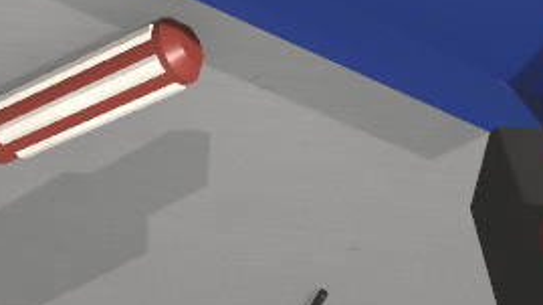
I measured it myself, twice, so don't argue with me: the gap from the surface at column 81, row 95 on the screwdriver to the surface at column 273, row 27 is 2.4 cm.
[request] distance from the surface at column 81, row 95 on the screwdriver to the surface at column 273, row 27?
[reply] 2.4 cm, as you mentioned.
